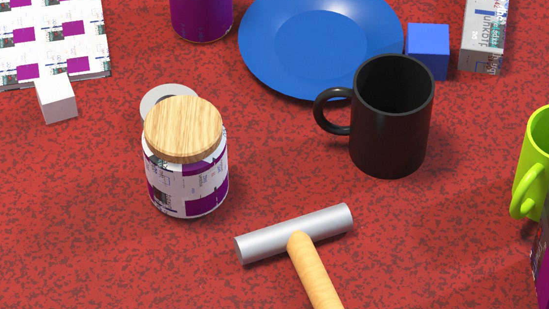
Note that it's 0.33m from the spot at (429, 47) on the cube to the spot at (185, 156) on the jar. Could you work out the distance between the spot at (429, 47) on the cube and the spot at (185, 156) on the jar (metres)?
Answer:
0.33m
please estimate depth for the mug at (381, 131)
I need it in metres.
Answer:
1.37m
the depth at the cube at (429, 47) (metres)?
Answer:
1.48m
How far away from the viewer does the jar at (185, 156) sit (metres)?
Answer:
1.31m
